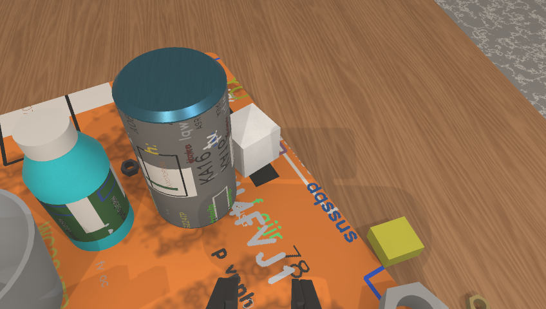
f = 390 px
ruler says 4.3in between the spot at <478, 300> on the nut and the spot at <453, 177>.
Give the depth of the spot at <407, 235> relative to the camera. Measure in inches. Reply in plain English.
11.1in.

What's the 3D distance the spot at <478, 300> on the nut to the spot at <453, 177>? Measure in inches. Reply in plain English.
4.3in

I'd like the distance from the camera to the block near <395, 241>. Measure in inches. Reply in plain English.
Depth: 11in.

